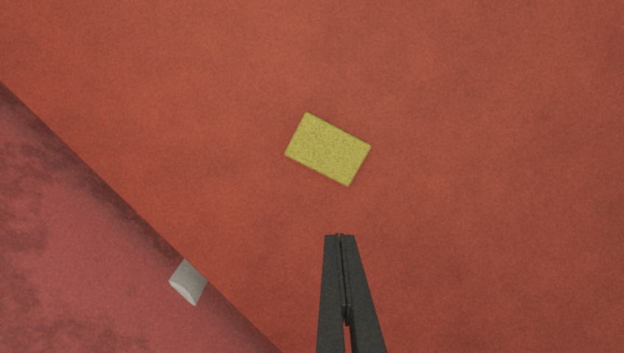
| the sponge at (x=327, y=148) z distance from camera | 40.3 cm |
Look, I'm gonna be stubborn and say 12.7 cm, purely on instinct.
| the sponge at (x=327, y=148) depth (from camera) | 40.3 cm |
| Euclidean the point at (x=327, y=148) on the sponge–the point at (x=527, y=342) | 41.8 cm |
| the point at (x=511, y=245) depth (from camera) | 46.6 cm |
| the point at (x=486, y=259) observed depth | 47.1 cm |
